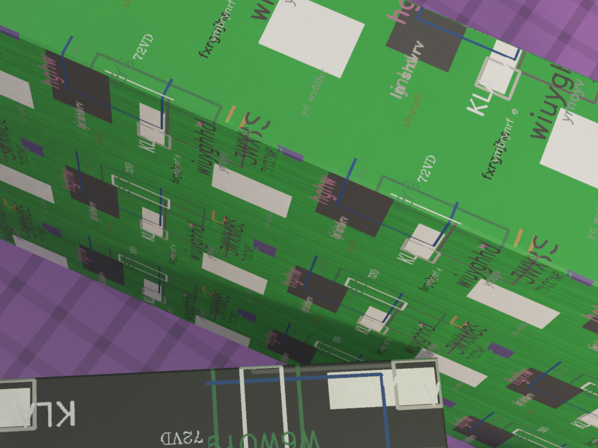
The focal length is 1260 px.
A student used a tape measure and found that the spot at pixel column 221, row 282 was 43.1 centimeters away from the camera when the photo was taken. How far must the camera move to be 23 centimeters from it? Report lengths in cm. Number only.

20.1

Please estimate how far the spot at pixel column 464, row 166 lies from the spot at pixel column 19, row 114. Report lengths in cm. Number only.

13.2

